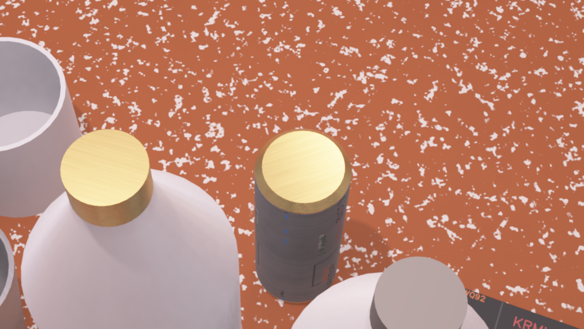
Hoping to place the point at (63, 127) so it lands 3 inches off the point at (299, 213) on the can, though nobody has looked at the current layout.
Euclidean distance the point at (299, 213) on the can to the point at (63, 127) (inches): 7.1
